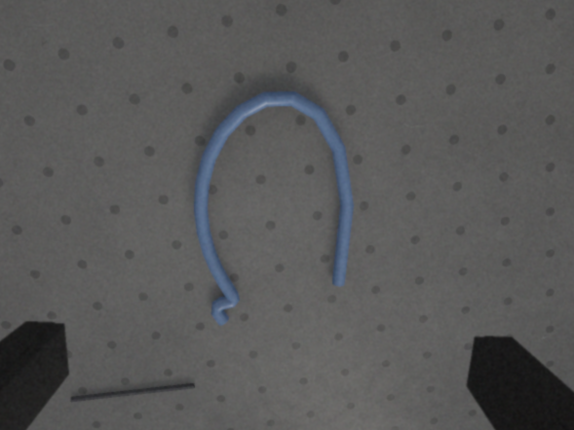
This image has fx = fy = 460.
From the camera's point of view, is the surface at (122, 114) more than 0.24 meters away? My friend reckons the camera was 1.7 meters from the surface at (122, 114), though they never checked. no
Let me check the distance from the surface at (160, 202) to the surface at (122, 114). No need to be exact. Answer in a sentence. A straight line from the surface at (160, 202) to the surface at (122, 114) would be 0.04 meters long.
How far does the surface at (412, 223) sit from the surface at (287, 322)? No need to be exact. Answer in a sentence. The direct distance between the surface at (287, 322) and the surface at (412, 223) works out to 0.08 meters.
